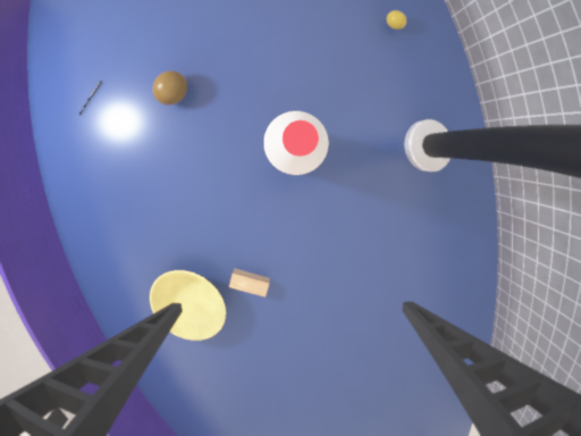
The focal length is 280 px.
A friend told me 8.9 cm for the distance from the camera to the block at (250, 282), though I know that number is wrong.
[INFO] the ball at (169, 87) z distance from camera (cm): 35.2
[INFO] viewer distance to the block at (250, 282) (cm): 45.2
